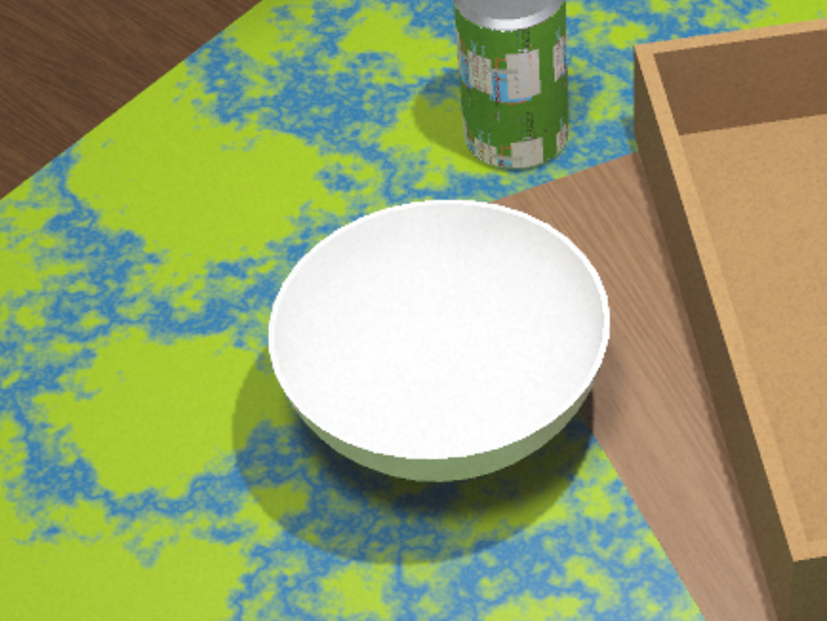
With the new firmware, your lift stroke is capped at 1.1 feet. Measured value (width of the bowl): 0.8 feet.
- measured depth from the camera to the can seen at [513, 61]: 5.7 feet
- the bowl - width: 0.8 feet
